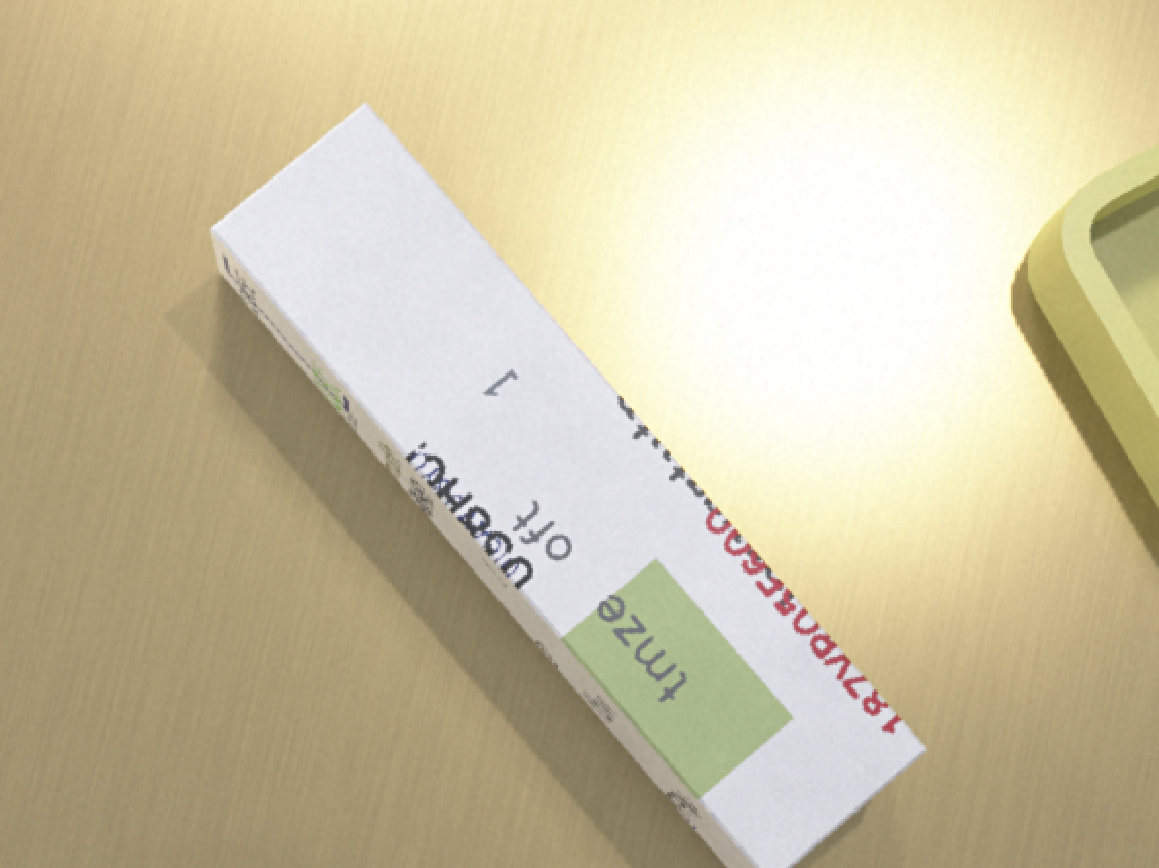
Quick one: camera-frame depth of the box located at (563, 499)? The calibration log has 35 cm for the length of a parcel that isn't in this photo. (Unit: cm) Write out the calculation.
Actual size ≈ 19.3 cm
Opposite edges: (281, 173), (840, 823)
Size in pixels = √((840 − 281)² + (823 − 173)²) = 857 px
Focal length ≈ 2400 px
Depth = focal length × actual size ÷ size in pixels = 2400 × 19.3 ÷ 857 = 54.0 cm
